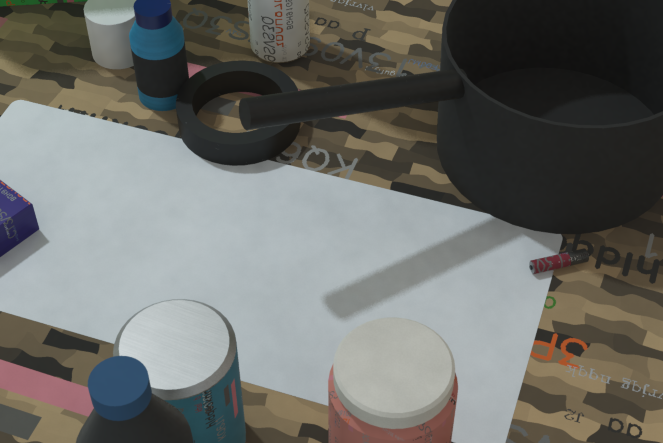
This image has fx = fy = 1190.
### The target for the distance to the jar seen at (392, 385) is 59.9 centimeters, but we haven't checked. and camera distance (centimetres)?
Looks like 66.3 centimeters.

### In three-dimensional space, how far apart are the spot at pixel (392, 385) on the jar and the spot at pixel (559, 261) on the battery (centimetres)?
Around 26.6 centimeters, point to point.

